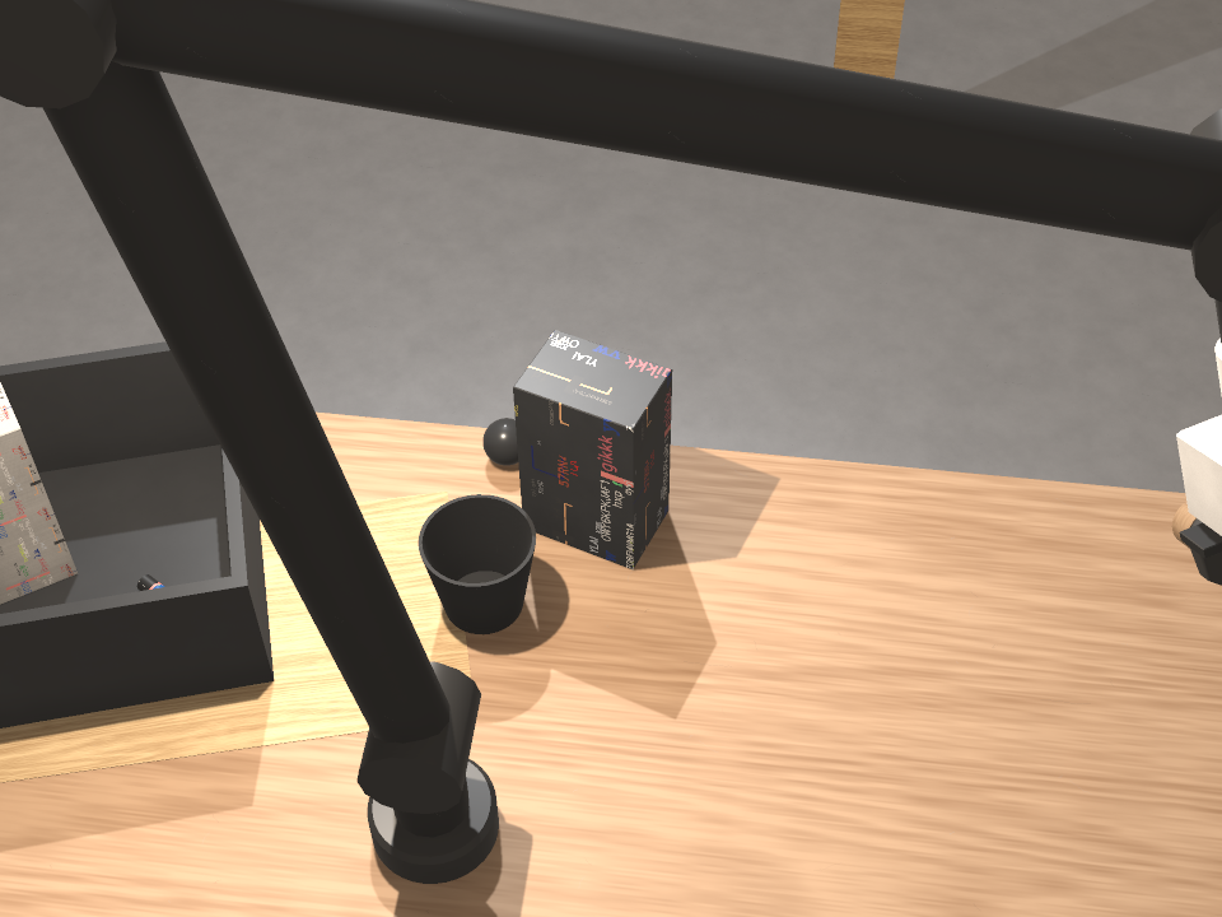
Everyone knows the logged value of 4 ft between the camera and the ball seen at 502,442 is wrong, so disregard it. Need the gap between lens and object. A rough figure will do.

Around 5 ft.

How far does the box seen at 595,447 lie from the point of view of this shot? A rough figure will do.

4 ft.

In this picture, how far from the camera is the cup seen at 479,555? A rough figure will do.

Somewhere near 4 ft.

